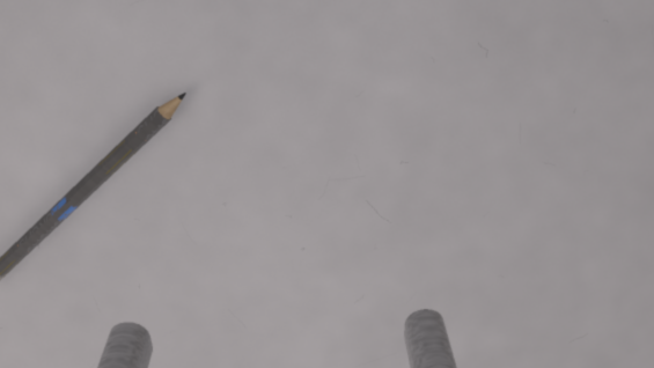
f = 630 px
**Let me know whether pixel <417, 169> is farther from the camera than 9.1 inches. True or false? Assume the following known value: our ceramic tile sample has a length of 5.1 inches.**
true

